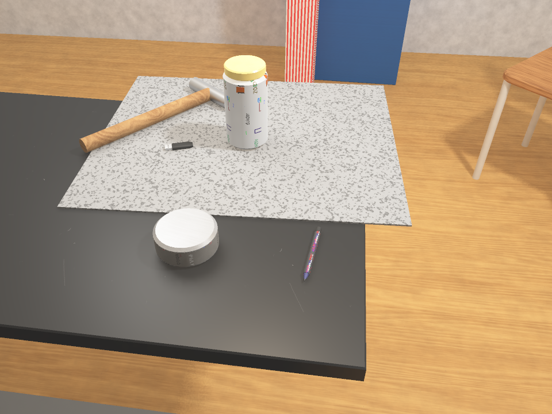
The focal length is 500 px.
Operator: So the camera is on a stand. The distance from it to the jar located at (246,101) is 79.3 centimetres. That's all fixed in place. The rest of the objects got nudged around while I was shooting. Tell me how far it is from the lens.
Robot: 79.3 centimetres
